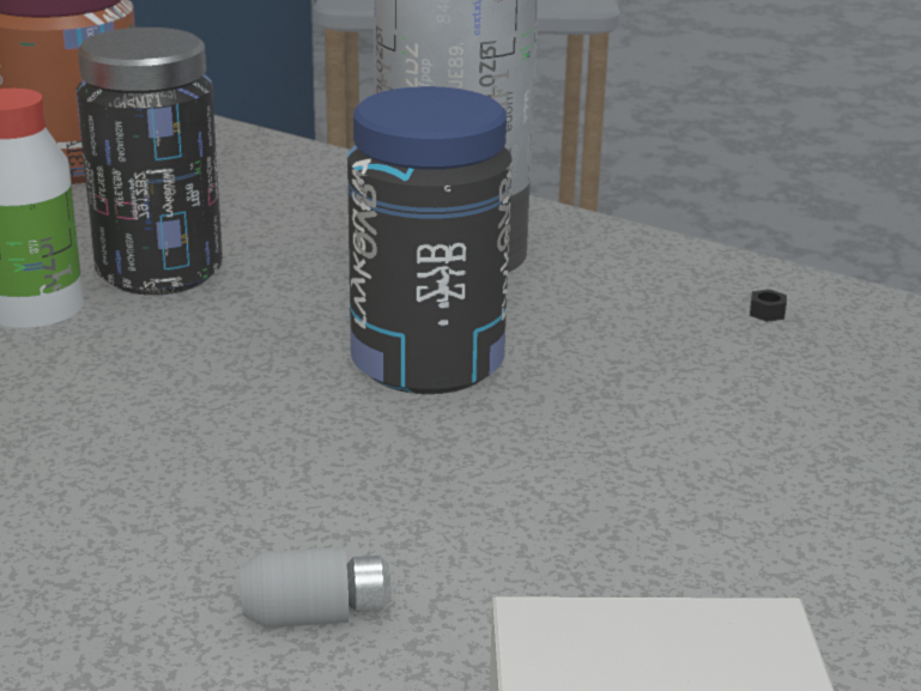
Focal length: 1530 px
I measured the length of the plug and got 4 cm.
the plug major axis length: 4 cm
